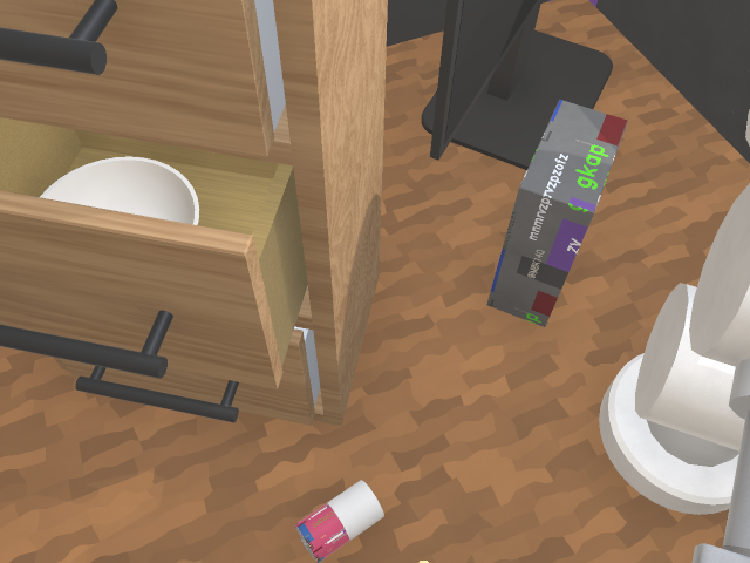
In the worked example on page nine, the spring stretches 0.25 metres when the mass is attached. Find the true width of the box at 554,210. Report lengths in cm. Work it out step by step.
Distance ≈ 53.1 cm
Opposite edges: (516, 197), (589, 224)
Size in pixels = √((589 - 516)² + (224 - 197)²) = 78 px
Focal length ≈ 700 px
Actual size = distance · size in pixels / focal length = 53.1 · 78 / 700 = 5.9 cm
